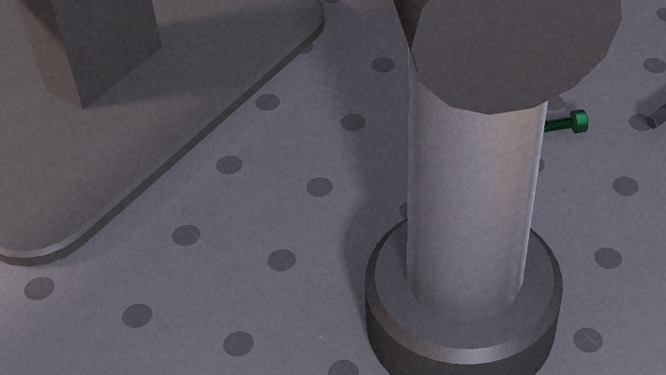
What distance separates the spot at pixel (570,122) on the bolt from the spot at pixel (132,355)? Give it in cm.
23 cm
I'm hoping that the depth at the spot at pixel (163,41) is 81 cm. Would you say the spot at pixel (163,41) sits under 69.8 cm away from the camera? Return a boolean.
true
